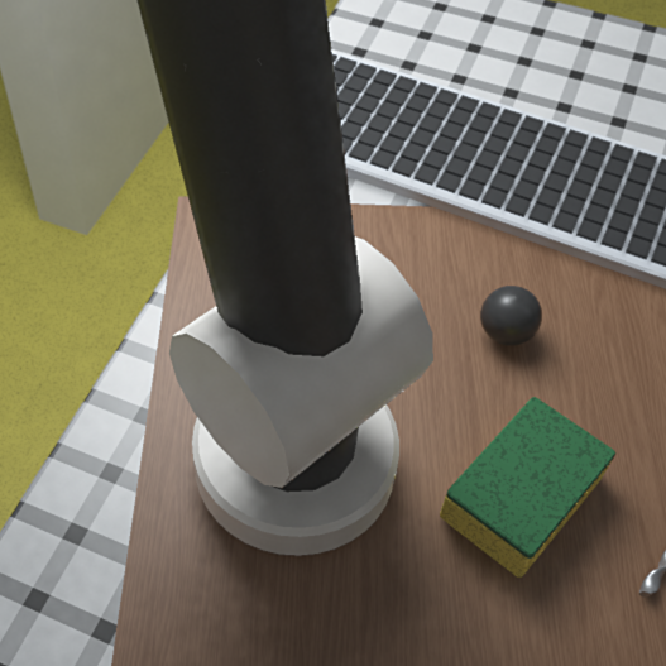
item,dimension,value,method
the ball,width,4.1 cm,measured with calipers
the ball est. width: 4.1 cm.
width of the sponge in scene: 6.4 cm.
